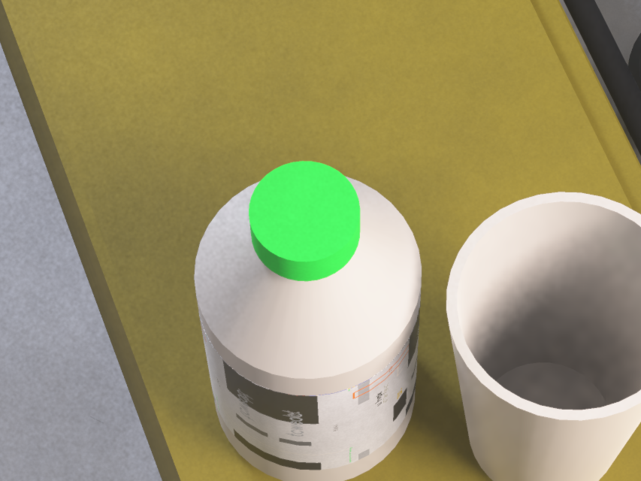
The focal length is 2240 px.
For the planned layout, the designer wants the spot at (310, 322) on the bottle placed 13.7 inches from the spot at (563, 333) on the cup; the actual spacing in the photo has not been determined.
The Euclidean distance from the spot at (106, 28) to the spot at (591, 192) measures 7 inches.
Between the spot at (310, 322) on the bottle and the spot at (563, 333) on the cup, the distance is 4.6 inches.
